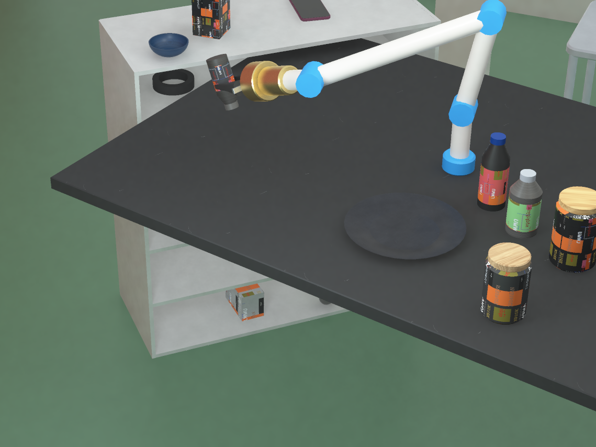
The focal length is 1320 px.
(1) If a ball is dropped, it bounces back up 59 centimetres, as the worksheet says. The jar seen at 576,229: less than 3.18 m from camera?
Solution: yes
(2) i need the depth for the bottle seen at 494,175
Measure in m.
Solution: 2.6 m
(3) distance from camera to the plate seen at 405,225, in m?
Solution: 2.59 m
